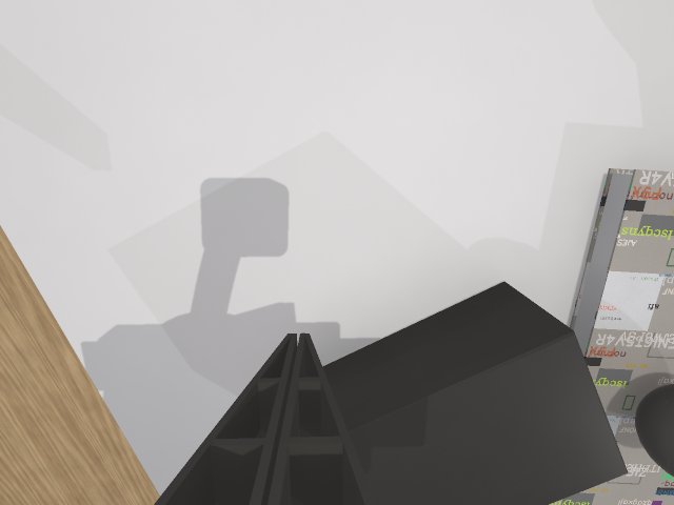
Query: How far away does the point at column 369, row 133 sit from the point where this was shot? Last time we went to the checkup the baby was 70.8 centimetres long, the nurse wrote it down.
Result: approximately 14.9 centimetres
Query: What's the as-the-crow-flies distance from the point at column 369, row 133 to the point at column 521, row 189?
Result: approximately 7 centimetres
